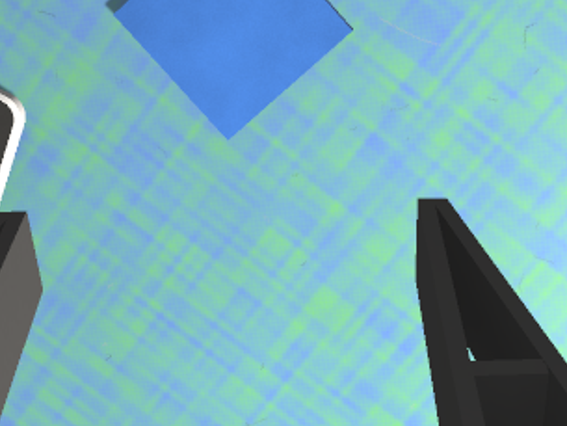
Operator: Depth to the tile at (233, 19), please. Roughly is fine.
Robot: Approx. 37 cm
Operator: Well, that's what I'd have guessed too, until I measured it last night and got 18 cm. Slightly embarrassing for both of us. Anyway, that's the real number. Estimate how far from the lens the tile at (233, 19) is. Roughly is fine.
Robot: 18 cm
